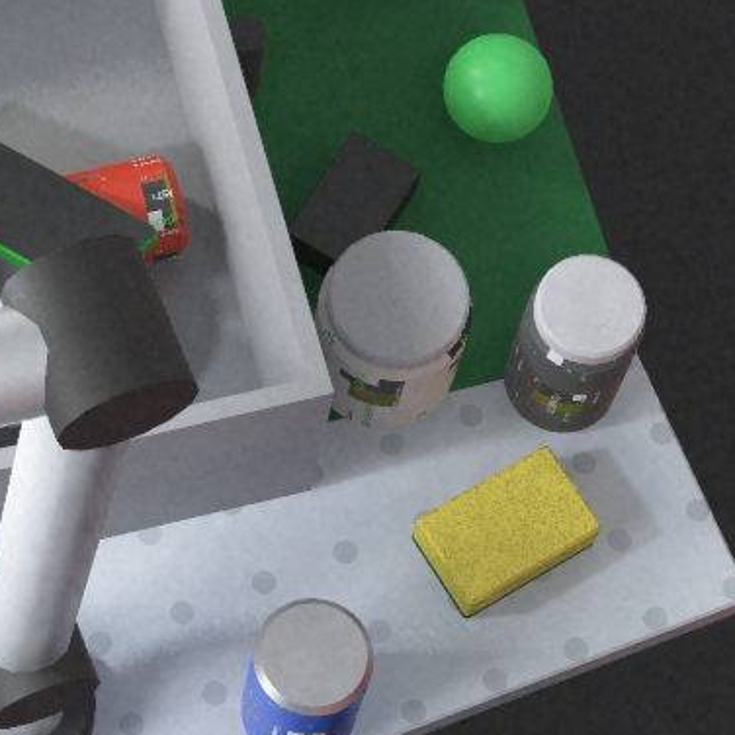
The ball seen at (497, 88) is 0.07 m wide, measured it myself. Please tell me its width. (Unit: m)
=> 0.07 m
